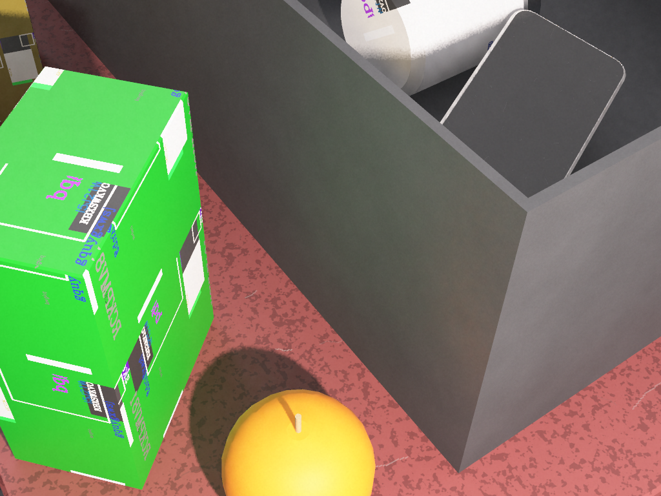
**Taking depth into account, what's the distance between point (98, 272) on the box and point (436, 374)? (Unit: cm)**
15.5 centimetres

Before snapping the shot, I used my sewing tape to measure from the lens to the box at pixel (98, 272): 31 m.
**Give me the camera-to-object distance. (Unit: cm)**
I think there's been a mix-up: it looks like 31 centimetres, not 31 m.

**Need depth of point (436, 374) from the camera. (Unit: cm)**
39.3 centimetres

